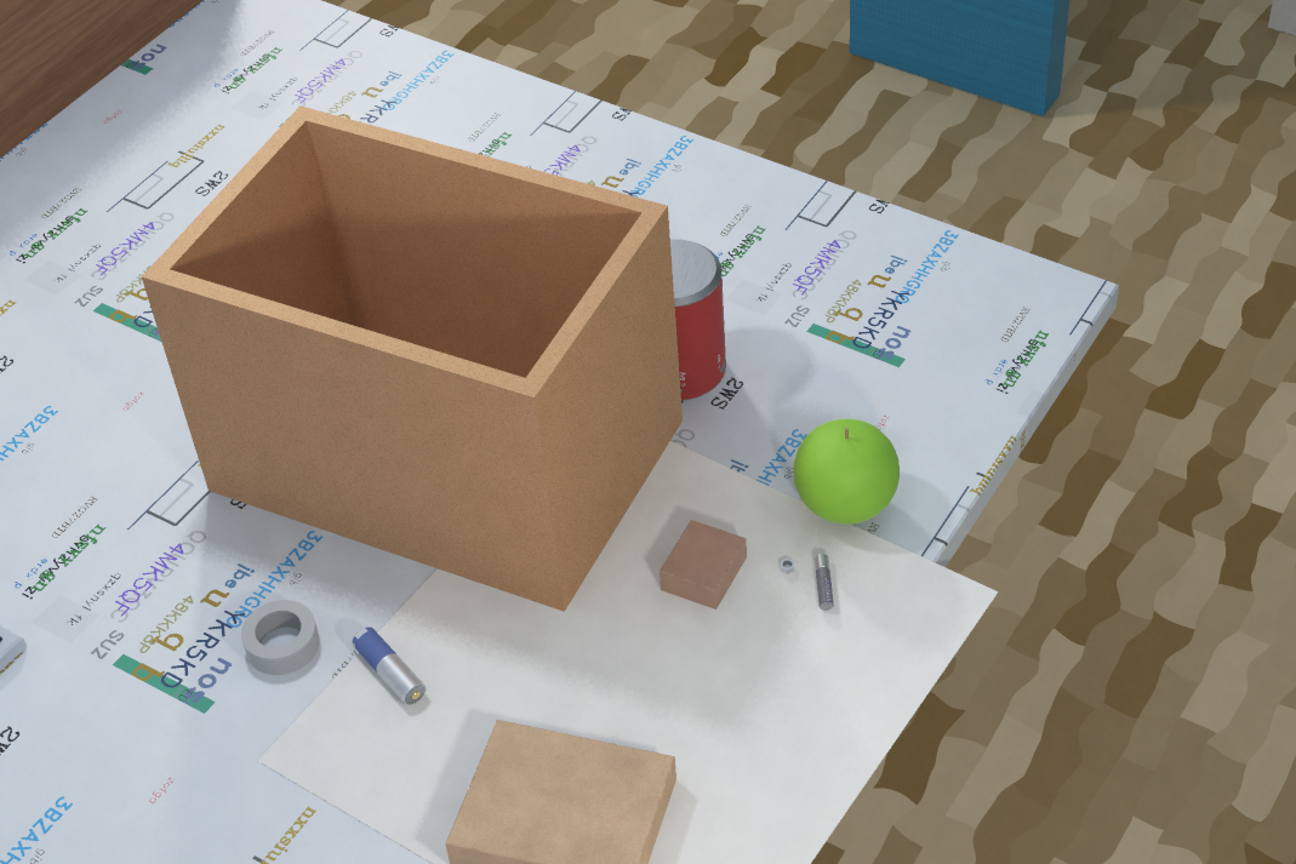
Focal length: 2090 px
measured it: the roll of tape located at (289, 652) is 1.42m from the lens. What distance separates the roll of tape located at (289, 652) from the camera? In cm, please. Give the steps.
Distance from the camera ≈ 142.0 cm (given)
No estimate is needed, so the answer is 142.0 cm.
